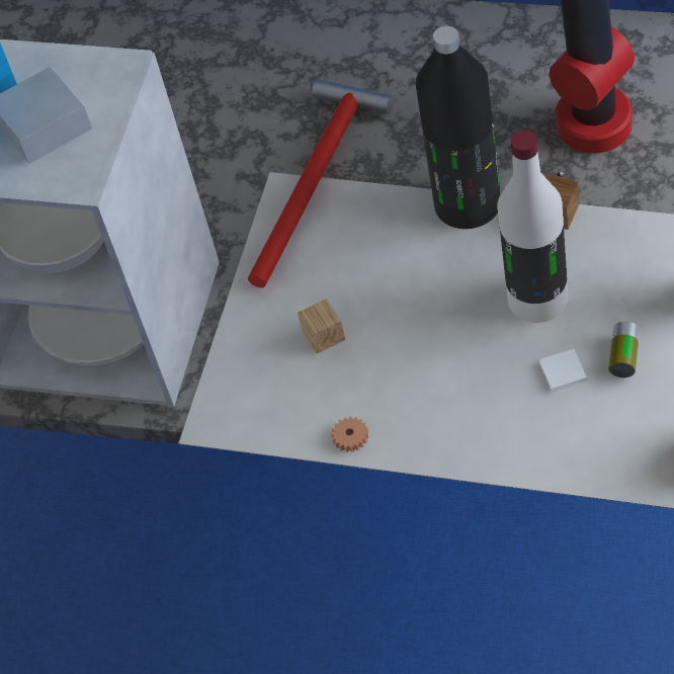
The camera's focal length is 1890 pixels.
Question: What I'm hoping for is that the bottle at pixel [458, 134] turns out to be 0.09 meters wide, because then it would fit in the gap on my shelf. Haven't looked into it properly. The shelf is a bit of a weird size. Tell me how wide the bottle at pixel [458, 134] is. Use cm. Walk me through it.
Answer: Depth ≈ 231.5 cm
Edges: (423, 131), (492, 123)
Size in pixels = √((492 − 423)² + (131 − 123)²) = 69 px
Real size = depth × size in pixels / focal length = 231.5 × 69 / 1890 = 8.5 cm
